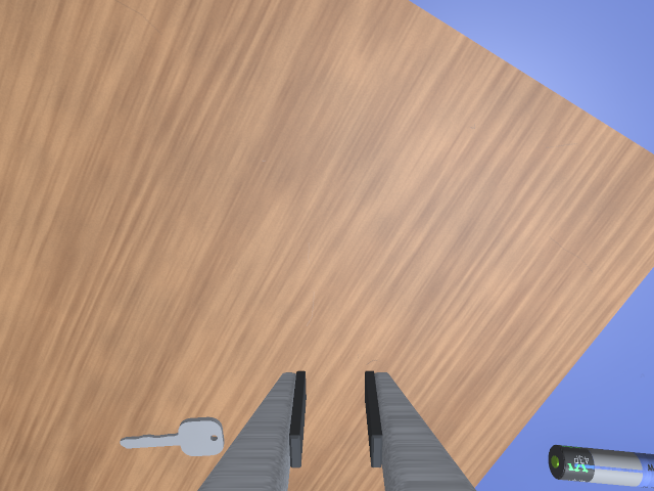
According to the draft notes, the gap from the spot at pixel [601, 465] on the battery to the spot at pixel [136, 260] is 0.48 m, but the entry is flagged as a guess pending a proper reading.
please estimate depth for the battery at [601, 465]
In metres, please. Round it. approx. 0.28 m
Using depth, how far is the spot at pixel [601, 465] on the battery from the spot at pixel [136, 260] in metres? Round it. approx. 0.27 m
